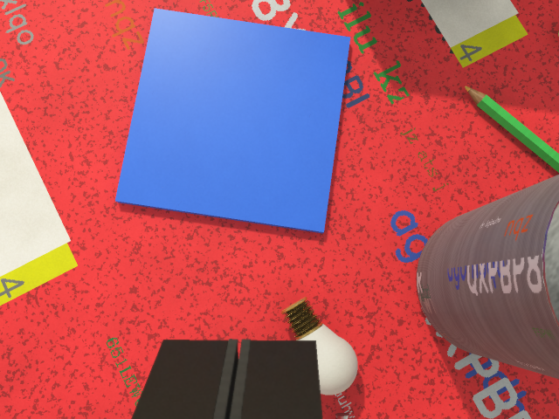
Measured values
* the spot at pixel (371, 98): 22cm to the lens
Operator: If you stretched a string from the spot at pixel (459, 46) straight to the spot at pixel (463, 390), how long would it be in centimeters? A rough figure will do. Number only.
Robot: 14
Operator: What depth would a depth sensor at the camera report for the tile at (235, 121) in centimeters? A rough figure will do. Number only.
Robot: 21
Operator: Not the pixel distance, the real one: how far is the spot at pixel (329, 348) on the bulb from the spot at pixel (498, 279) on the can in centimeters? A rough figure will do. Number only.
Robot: 7
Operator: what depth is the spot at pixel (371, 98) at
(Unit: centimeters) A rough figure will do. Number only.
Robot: 22
